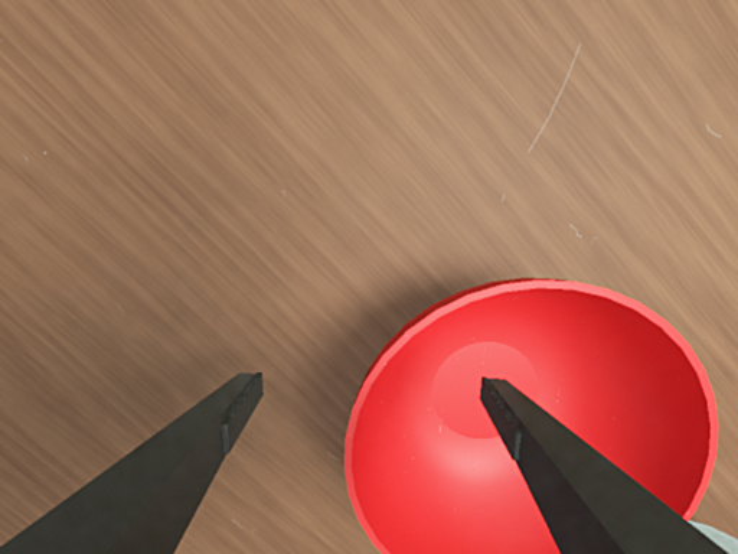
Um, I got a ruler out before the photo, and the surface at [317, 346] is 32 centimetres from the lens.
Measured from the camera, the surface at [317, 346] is 32 centimetres away.
